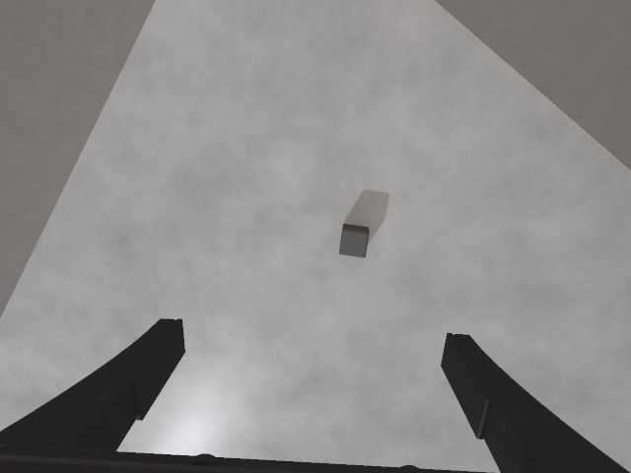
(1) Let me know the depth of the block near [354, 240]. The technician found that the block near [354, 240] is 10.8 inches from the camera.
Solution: 10.8 inches.
